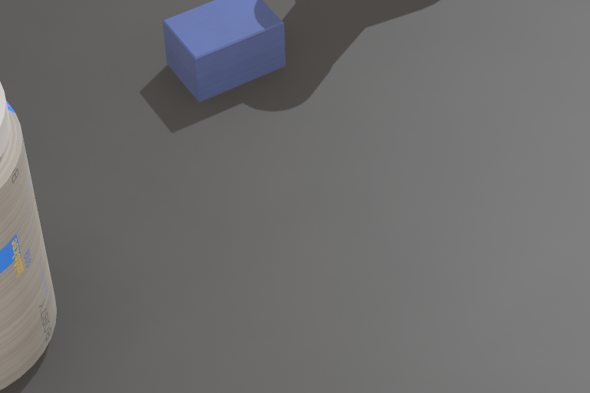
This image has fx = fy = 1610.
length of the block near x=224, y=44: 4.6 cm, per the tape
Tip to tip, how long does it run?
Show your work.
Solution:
Physical size ≈ 4.6 cm (your figure)
There's nothing to calculate: the length is 4.6 cm.
